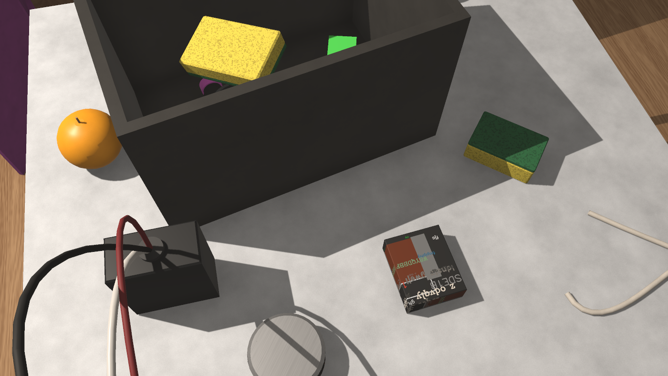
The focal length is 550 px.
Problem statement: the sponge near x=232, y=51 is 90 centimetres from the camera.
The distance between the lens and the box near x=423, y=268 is 86.9 centimetres.
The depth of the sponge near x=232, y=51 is 90 centimetres.
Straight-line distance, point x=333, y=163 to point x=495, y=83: 39.4 centimetres.
